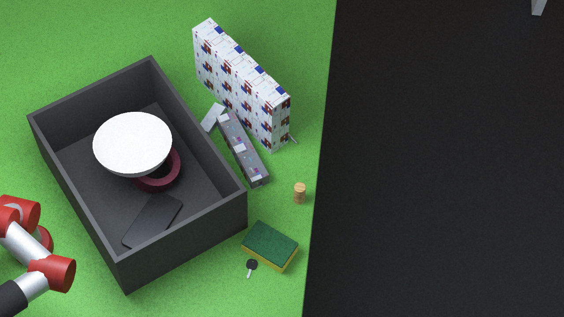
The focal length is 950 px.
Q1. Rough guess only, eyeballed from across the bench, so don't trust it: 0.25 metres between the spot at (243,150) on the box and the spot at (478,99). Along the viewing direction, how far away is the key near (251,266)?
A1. Approximately 2.02 metres.

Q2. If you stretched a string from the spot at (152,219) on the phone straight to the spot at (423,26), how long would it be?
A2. Approximately 1.44 metres.

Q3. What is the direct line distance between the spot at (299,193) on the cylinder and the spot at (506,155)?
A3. Approximately 1.07 metres.

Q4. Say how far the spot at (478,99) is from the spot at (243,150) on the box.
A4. Approximately 1.14 metres.

